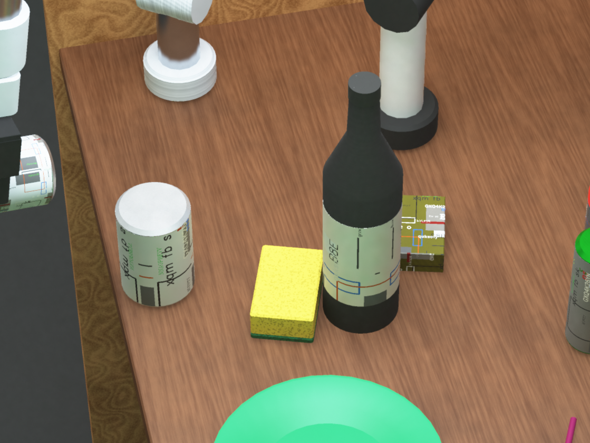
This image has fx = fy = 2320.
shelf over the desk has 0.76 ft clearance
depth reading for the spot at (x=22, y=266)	11 ft
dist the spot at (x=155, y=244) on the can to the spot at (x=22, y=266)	4 ft
